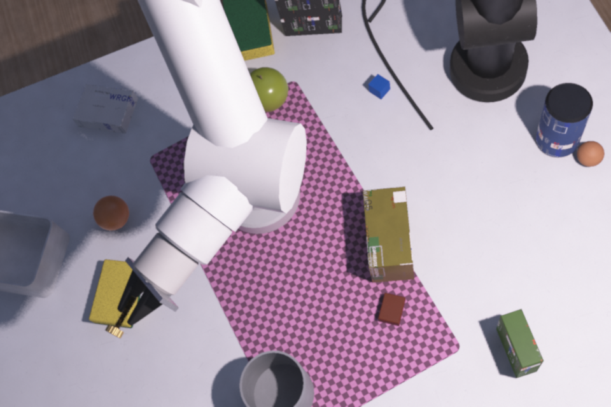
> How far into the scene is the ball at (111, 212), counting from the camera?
125 centimetres
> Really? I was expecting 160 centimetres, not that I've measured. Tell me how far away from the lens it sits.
125 centimetres
